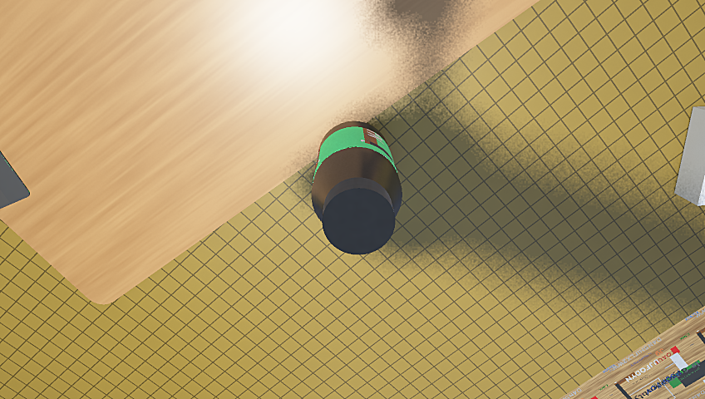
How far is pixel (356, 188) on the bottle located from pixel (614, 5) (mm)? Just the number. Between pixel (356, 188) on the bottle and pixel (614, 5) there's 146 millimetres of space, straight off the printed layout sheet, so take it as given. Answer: 146
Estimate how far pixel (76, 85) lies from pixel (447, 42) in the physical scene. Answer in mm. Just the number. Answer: 163
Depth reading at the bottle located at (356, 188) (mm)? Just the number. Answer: 147
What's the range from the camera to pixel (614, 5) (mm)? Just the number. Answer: 200
